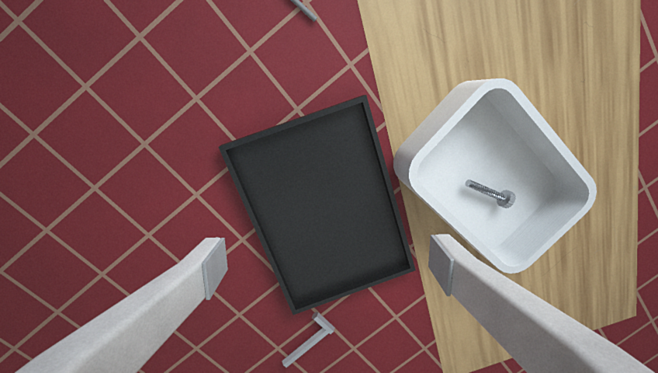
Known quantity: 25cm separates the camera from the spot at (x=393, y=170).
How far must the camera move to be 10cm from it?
15cm

